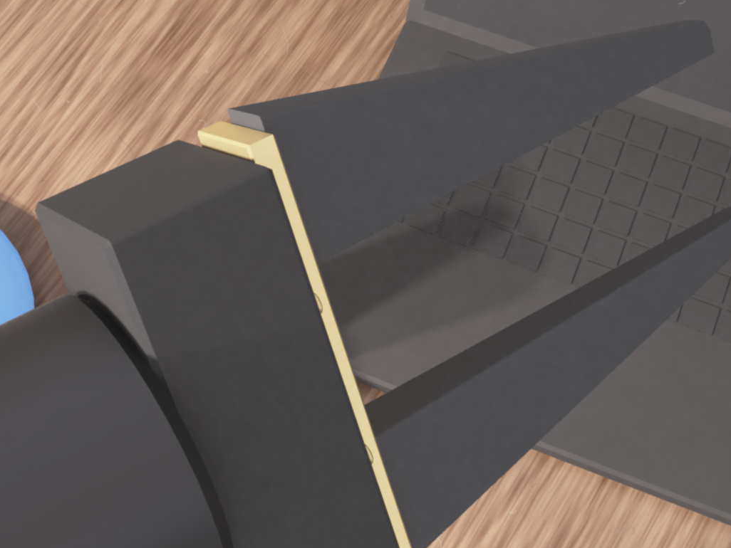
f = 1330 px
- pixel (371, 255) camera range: 704 millimetres
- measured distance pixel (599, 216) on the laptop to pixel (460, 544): 192 millimetres
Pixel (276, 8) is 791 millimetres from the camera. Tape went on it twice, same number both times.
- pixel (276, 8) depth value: 791 millimetres
